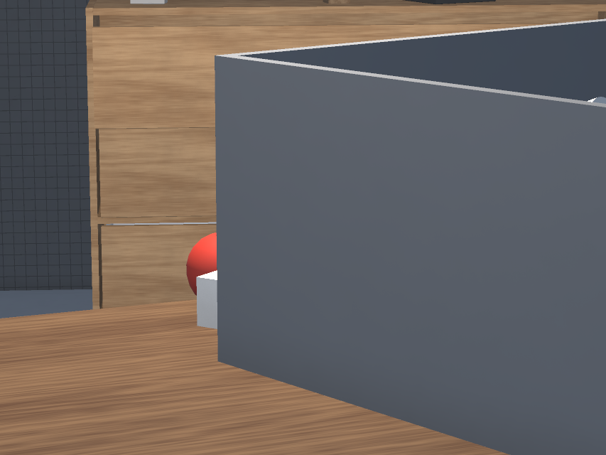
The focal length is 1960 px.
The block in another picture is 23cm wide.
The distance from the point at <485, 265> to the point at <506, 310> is 3cm.
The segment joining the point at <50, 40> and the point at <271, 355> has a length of 325cm.
